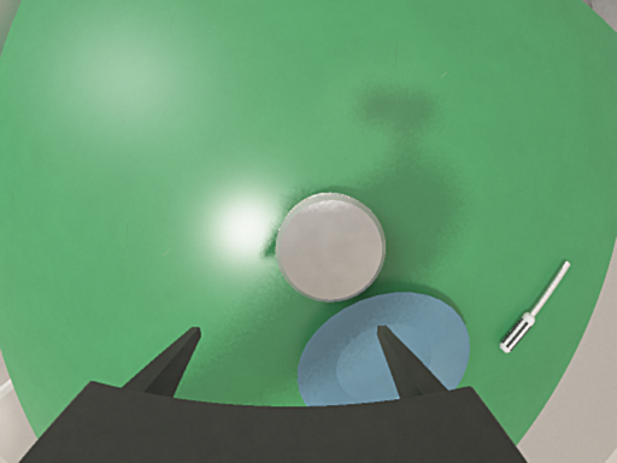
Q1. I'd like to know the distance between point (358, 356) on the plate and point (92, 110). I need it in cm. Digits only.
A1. 37.2

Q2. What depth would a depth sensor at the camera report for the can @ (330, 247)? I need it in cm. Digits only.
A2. 21.7

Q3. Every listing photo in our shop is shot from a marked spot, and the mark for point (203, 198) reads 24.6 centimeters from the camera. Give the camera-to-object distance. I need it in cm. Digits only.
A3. 24.6

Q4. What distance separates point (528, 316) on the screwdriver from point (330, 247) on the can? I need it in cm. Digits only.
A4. 24.6

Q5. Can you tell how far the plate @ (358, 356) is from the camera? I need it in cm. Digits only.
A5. 26.9

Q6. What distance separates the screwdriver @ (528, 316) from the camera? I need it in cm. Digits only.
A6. 25.4

